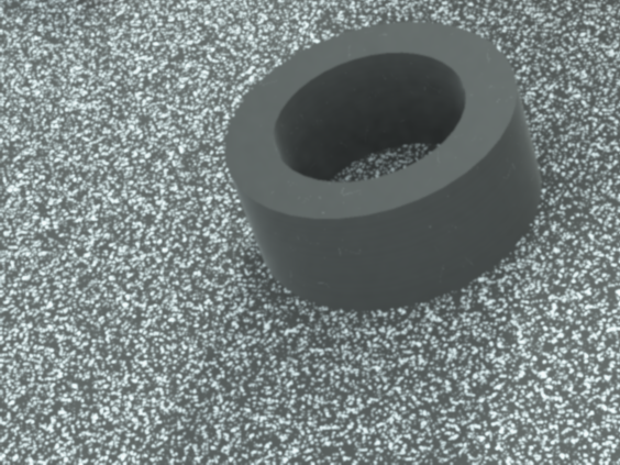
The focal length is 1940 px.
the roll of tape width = 11 cm
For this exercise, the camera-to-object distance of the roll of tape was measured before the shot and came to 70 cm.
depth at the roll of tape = 70 cm
